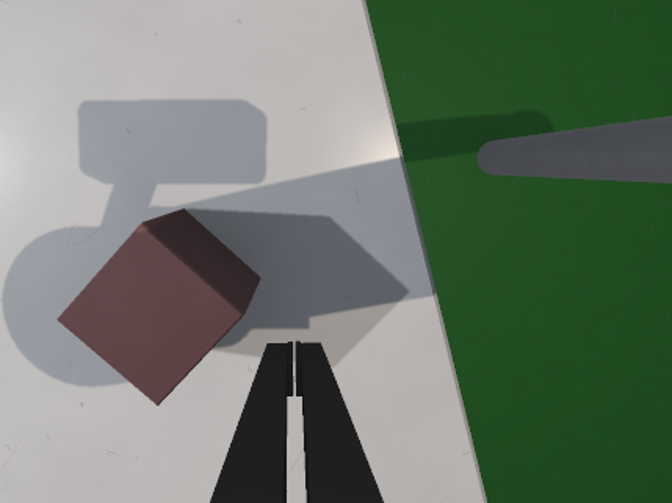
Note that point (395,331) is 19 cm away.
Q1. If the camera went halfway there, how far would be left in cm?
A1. It works out to 9.5 cm.

